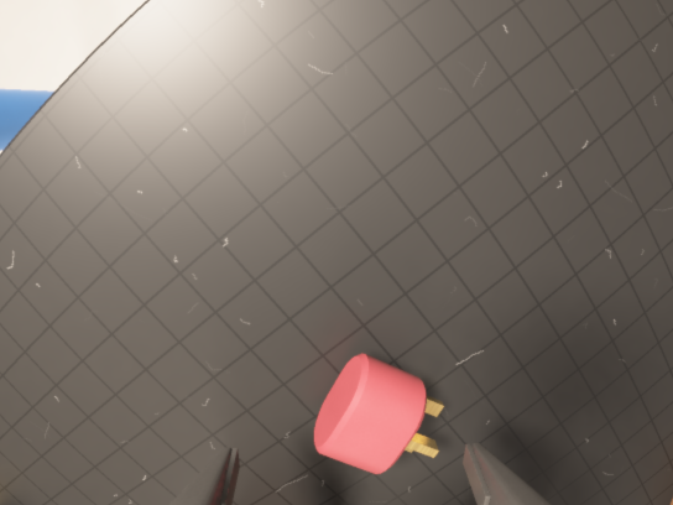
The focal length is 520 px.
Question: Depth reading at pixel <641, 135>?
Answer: Roughly 208 millimeters

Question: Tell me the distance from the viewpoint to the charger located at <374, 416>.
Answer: Roughly 195 millimeters

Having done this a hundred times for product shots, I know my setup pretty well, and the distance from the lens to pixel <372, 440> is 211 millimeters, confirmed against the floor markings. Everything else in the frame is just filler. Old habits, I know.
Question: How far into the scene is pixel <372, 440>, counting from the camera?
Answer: 211 millimeters

